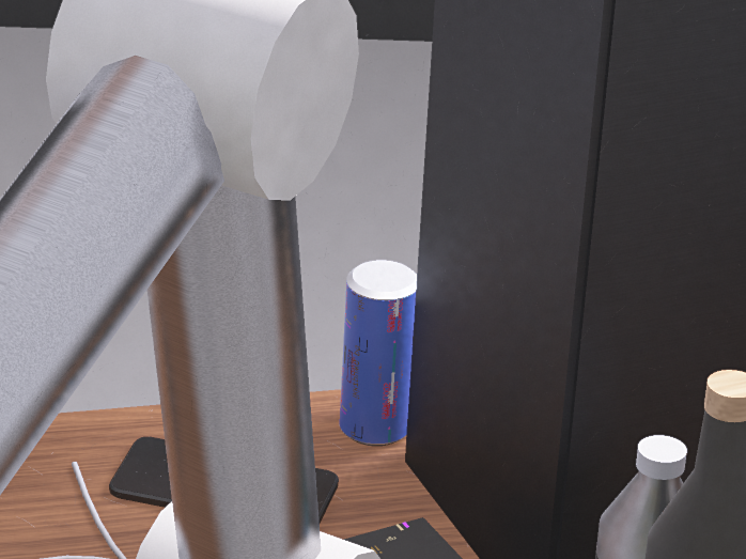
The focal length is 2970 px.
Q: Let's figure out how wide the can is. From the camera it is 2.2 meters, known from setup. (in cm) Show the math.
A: Depth = 220.0 cm (from the question)
Opposite edges: (343, 351), (410, 355)
Apparent size = sqrt((410 - 343)^2 + (355 - 351)^2) = 67 px
Real size = depth * apparent size / focal length = 220.0 * 67 / 2970 = 5.0 cm
